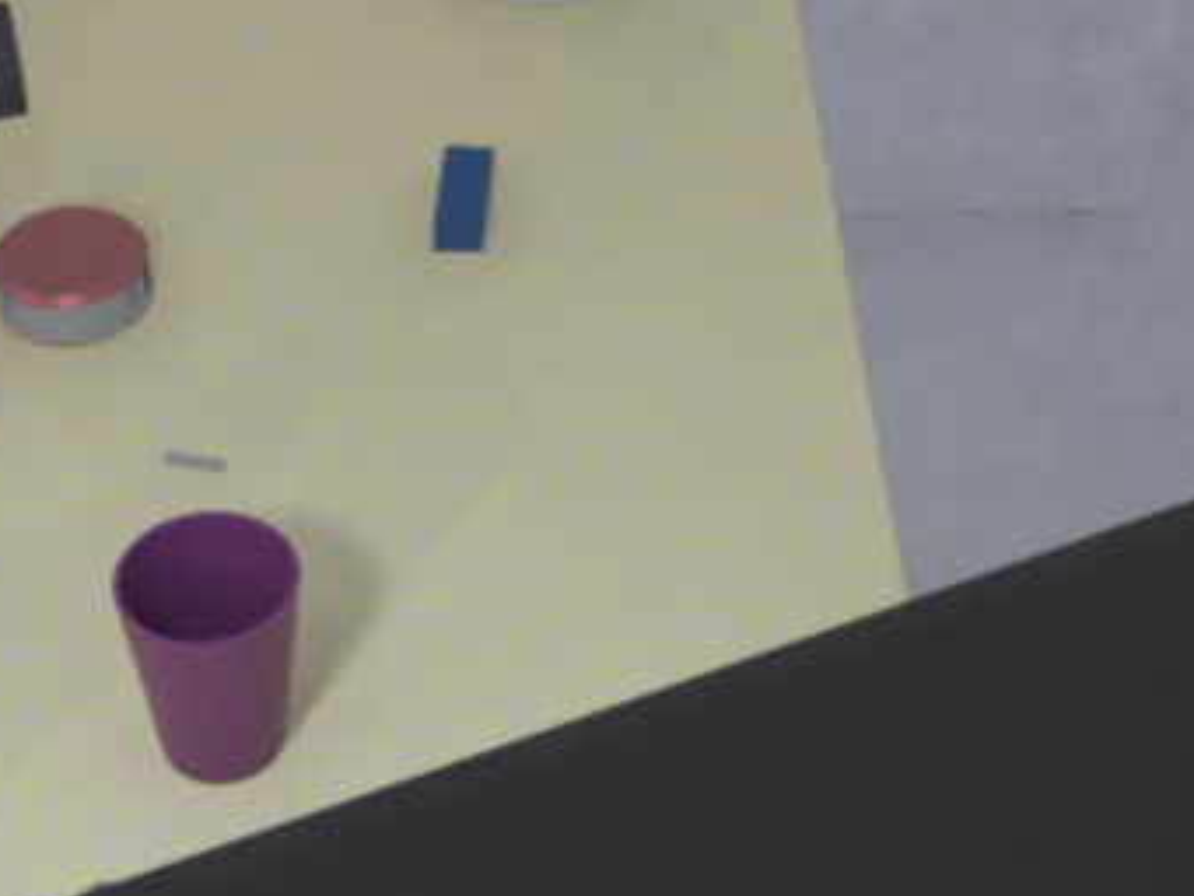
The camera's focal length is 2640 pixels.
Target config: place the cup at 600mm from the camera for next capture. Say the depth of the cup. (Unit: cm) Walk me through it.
Physical span ~ 11.8 cm
Endpoints: (206, 512), (206, 782)
Span in the image = 782 - 512 = 270 px
Depth = focal length * physical span / span in the image = 2640 * 11.8 / 270 = 115.4 cm
